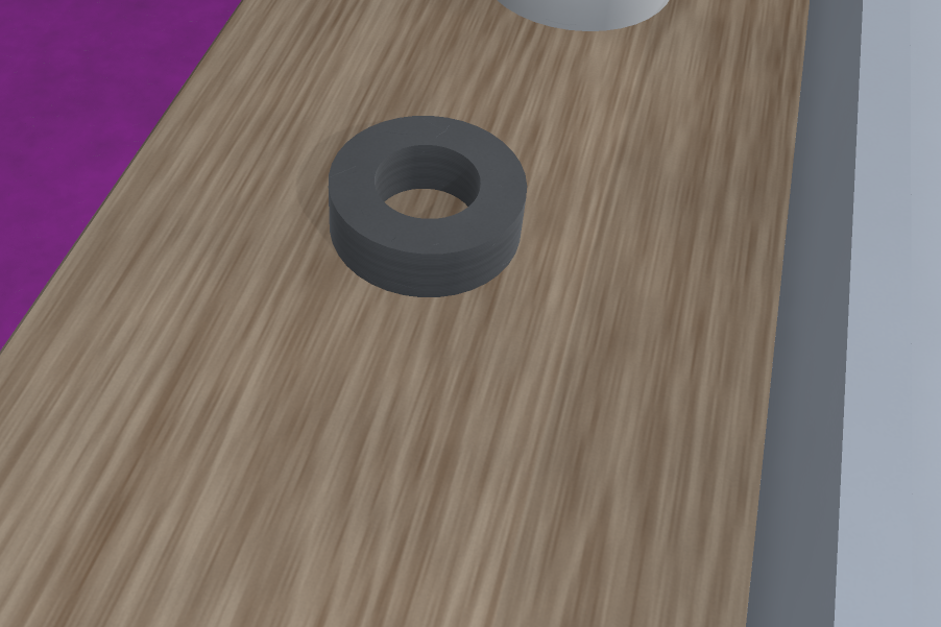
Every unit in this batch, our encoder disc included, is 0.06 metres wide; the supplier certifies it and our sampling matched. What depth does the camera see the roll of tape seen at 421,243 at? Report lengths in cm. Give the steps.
Actual size: about 5.7 cm
Endpoints: (329, 206), (524, 206)
Apparent size = 524 - 329 = 195 px
Focal length: about 1140 px
Depth = focal length * actual size / apparent size = 1140 * 5.7 / 195 = 33.3 cm
